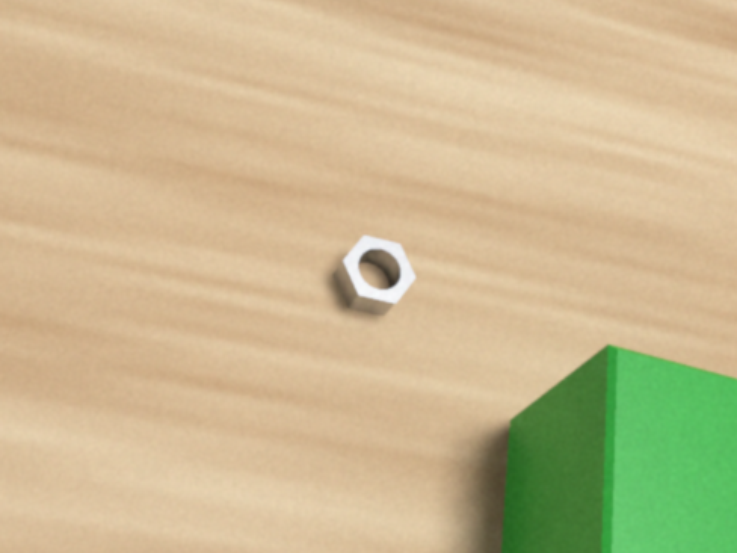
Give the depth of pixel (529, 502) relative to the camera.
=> 20.2 centimeters
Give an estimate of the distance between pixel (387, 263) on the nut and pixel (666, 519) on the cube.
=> 5.8 centimeters
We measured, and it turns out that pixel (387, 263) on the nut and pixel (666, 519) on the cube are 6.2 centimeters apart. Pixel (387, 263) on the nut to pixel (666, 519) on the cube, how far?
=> 6.2 centimeters
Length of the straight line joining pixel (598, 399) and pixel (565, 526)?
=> 1.8 centimeters
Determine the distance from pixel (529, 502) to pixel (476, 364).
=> 2.7 centimeters
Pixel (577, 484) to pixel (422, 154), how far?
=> 6.9 centimeters
